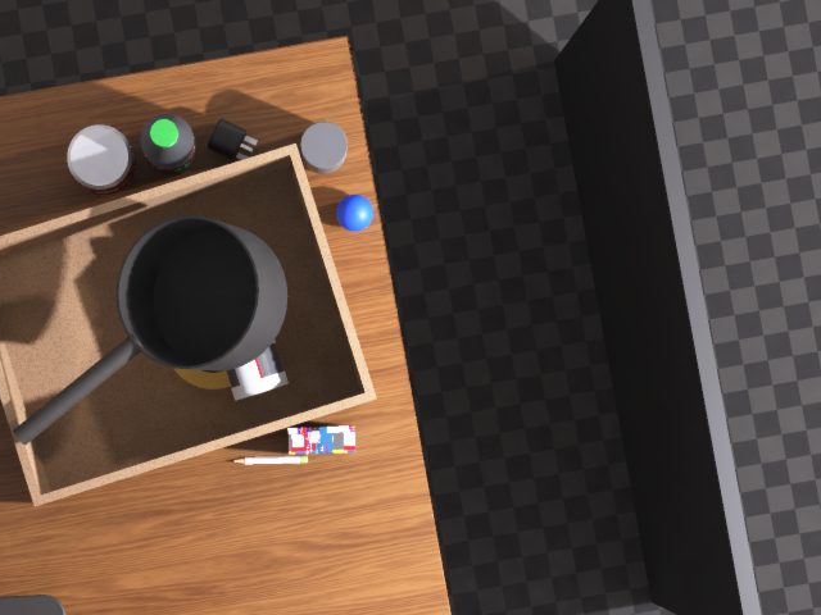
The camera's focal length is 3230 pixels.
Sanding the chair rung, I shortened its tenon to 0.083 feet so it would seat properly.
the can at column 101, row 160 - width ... 0.3 feet
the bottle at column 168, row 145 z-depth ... 11.7 feet
